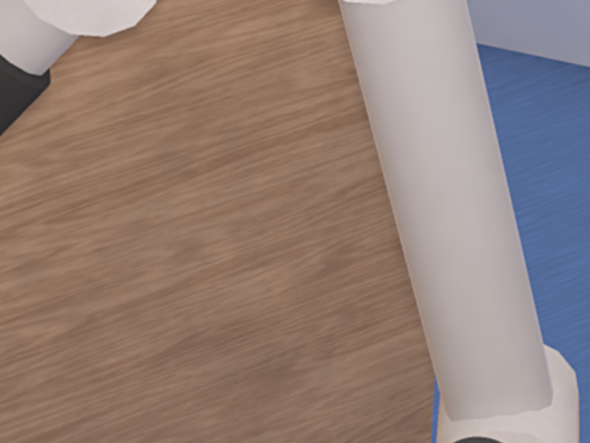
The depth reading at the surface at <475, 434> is 40.3 inches.
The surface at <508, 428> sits 40.2 inches from the camera.
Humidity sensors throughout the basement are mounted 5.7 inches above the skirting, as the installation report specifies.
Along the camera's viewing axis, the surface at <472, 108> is 37.4 inches out.
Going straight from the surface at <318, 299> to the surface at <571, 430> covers 19 inches.
